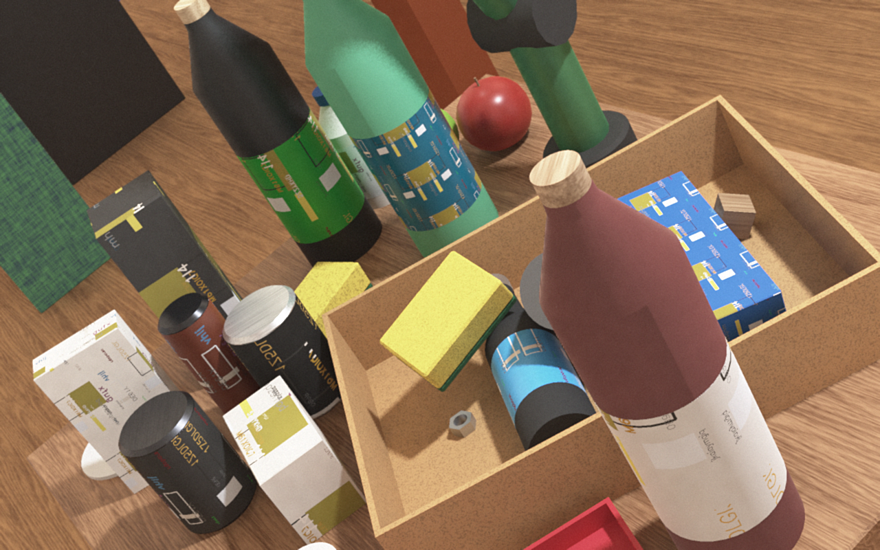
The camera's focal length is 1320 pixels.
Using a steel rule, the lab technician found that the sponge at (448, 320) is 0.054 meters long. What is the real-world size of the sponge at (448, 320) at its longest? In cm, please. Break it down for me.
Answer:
True span ≈ 5.4 cm (as stated)
There's nothing to calculate: the length is 5.4 cm.
